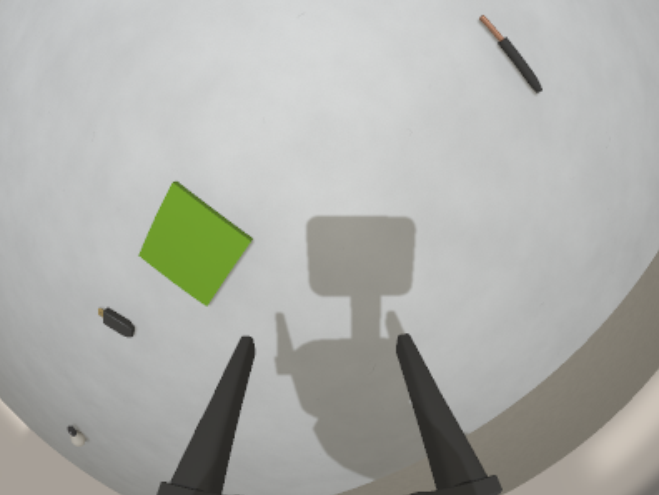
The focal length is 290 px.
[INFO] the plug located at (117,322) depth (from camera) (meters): 0.173
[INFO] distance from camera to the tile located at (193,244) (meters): 0.153
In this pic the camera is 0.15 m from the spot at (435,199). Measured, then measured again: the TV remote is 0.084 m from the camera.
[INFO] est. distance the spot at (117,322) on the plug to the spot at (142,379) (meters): 0.073
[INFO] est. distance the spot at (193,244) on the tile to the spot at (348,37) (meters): 0.14
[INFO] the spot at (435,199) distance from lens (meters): 0.15
